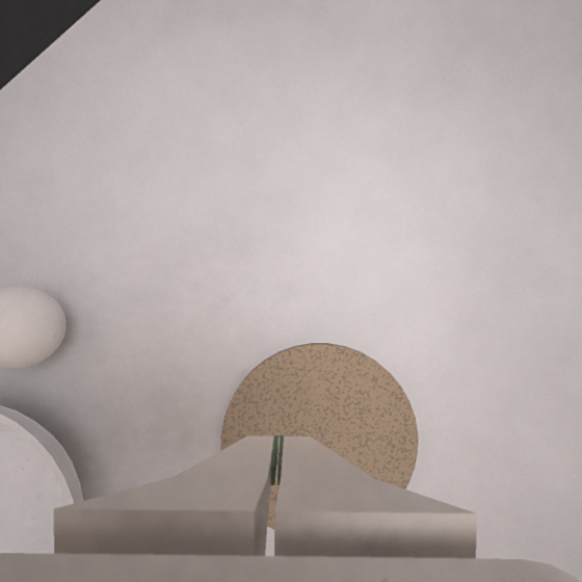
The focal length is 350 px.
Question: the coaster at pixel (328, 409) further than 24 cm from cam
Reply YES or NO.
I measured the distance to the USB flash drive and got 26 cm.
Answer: NO.

